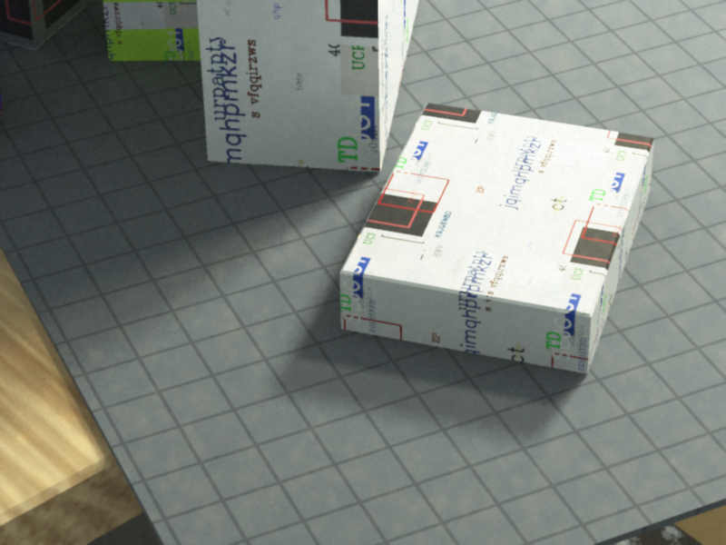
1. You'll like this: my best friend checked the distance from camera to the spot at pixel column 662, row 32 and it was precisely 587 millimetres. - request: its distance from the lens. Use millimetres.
587 millimetres.
